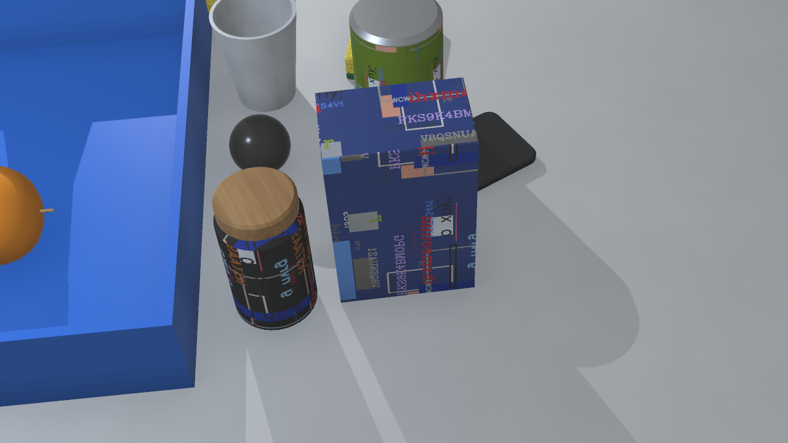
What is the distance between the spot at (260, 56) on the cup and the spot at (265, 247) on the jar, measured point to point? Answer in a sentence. It's about 23.1 centimeters.
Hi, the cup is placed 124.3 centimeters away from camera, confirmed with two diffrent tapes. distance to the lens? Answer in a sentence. The depth is 124.3 centimeters.
